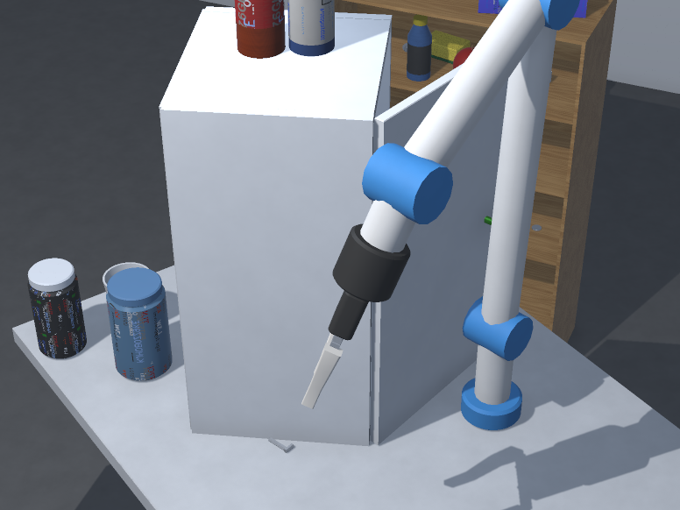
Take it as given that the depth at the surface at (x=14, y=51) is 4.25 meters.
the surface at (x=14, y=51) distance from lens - 4.25 meters
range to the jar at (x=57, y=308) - 1.77 meters
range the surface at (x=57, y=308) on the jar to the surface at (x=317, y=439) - 0.4 meters
